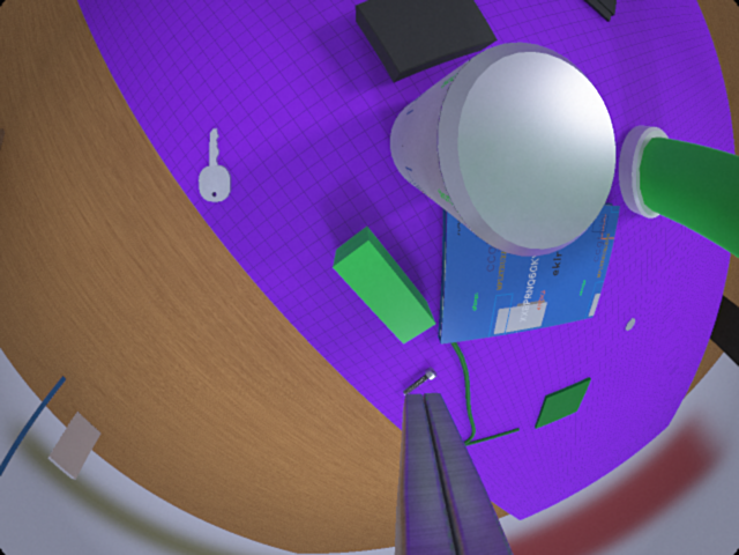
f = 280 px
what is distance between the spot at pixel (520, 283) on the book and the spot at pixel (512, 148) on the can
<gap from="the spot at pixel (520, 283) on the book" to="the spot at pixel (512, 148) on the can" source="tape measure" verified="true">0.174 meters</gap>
0.174 meters
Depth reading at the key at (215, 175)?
0.17 meters
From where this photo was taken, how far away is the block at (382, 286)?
0.182 meters
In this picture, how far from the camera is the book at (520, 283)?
0.209 meters
